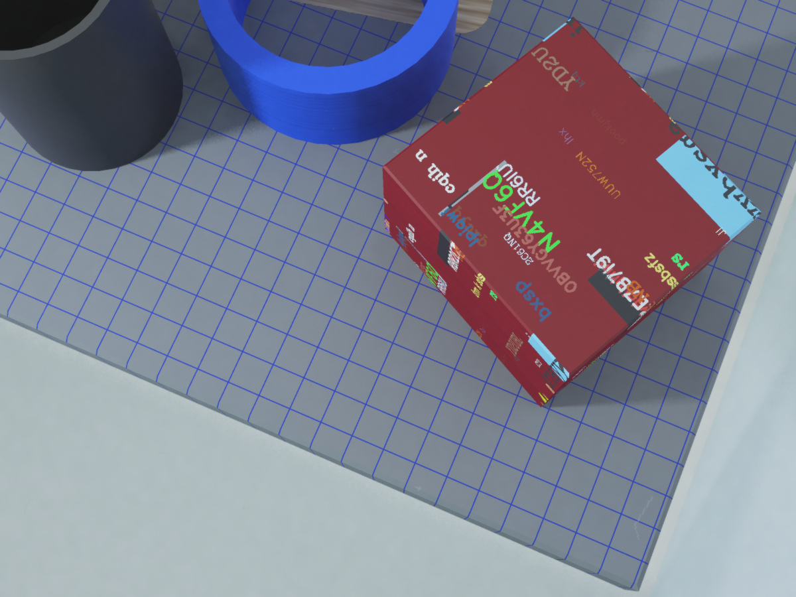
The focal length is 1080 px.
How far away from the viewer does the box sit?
0.349 m
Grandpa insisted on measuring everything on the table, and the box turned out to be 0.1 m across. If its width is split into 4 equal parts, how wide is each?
0.025 m
